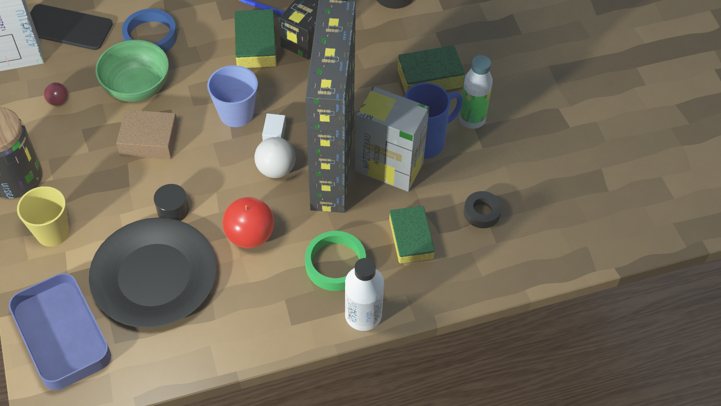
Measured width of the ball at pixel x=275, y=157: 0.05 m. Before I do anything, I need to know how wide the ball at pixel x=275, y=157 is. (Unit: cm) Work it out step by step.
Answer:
True span ≈ 5.0 cm (given)
No estimate is needed, so the answer is 5.0 cm.
